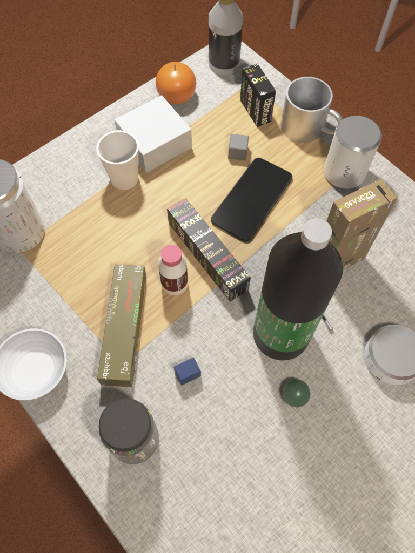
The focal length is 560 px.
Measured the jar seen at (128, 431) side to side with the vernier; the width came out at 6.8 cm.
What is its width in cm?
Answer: 6.8 cm
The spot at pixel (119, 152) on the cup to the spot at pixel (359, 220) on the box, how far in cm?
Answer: 42.7 cm
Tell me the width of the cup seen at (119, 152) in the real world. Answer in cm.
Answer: 5.9 cm
